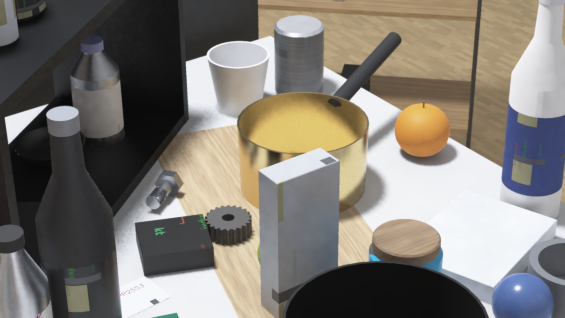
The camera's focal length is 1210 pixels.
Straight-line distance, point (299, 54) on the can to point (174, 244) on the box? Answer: 44.9 centimetres
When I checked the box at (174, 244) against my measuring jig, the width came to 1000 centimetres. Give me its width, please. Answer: About 8.6 centimetres, going by the photo. Is 1000 centimetres a typo?
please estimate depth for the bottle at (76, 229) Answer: 116.5 centimetres
